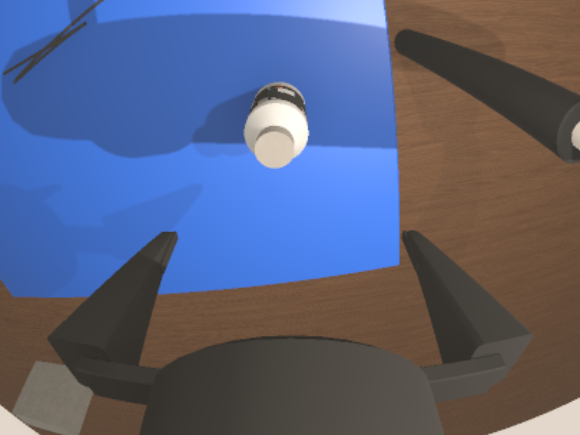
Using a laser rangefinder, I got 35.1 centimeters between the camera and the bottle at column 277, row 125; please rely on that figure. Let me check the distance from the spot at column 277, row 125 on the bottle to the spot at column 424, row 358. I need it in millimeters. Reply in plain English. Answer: 2913 mm
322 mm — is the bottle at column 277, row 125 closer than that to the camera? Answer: No.
